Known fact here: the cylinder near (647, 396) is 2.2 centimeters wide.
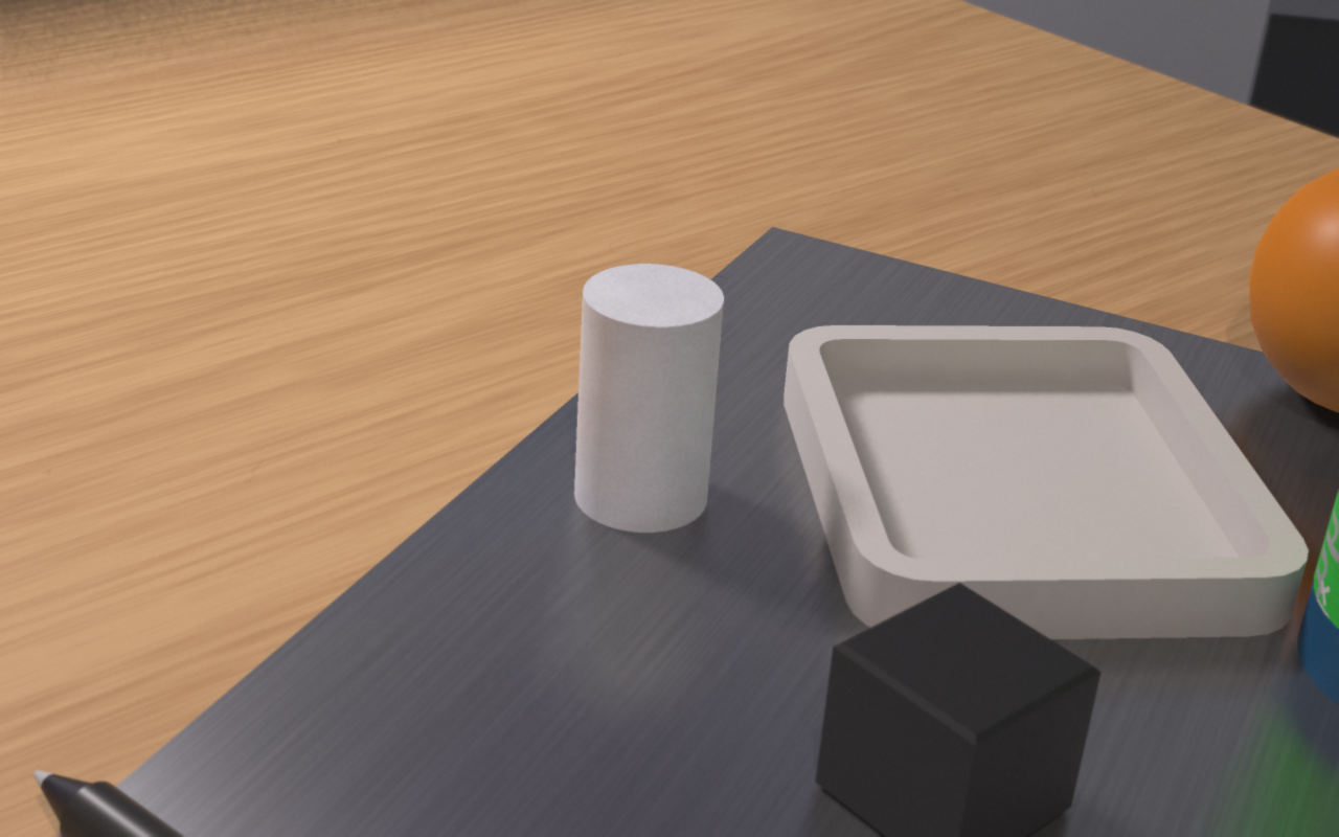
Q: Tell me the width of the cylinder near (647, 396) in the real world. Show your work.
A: Physical size = 2.2 cm, as given
No estimate is needed, so the answer is 2.2 cm.
